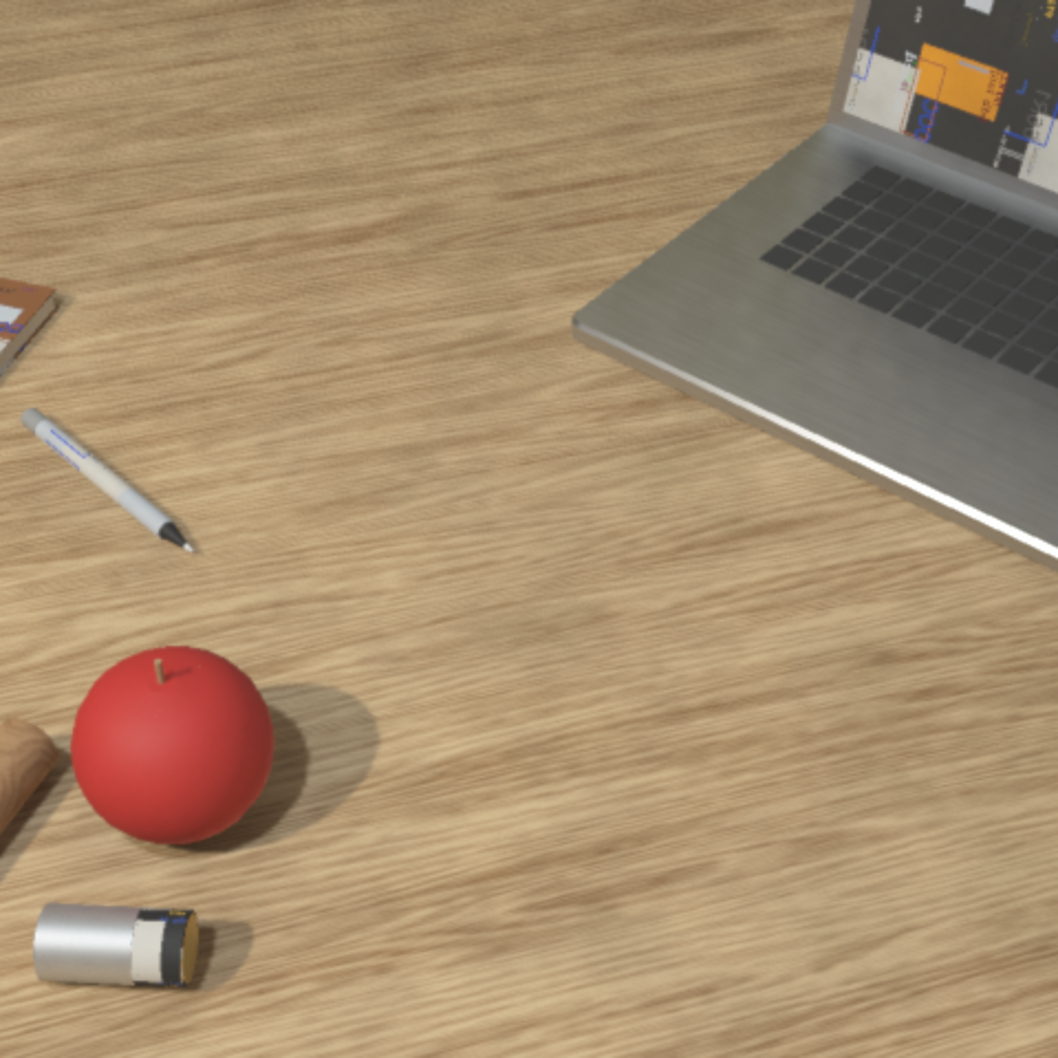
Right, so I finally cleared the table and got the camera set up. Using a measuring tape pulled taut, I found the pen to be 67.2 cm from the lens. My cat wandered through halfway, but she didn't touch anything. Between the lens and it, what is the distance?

67.2 cm

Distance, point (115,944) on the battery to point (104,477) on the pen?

21 cm

